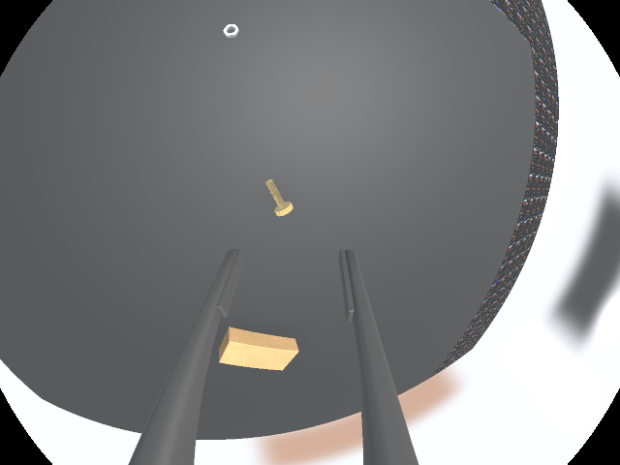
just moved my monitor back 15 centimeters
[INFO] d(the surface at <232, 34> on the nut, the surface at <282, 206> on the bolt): 13.9 centimeters.
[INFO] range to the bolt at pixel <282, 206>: 16.2 centimeters.
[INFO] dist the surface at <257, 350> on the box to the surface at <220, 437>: 62.8 centimeters.
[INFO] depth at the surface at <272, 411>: 36.7 centimeters.
